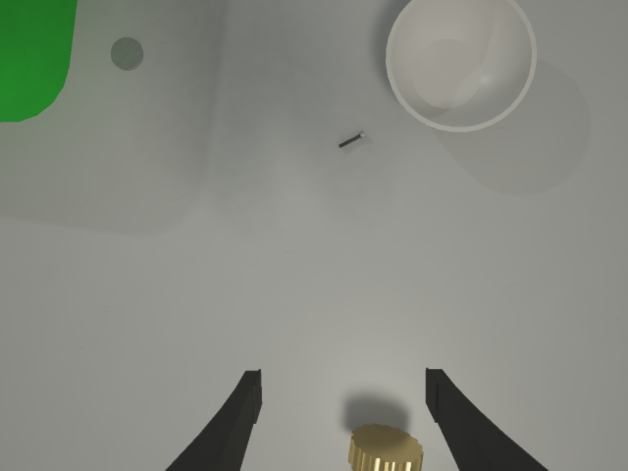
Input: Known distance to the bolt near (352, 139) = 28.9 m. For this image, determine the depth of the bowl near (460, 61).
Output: 28.4 centimeters
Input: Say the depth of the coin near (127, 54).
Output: 29.3 centimeters
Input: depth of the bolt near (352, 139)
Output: It looks closer to 28.9 centimeters, so I'd double-check that 28.9 m.
